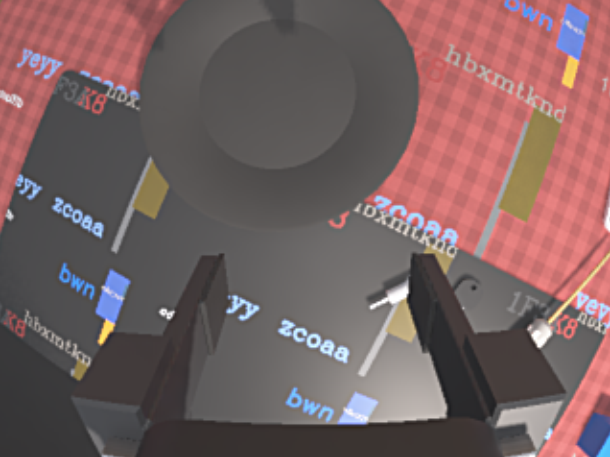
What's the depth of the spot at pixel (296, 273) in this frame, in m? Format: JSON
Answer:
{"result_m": 0.286}
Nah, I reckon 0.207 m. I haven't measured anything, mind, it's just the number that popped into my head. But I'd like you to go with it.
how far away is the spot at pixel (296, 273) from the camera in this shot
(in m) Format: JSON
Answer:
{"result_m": 0.286}
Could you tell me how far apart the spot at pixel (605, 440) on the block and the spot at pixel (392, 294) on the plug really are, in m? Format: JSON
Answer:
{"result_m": 0.22}
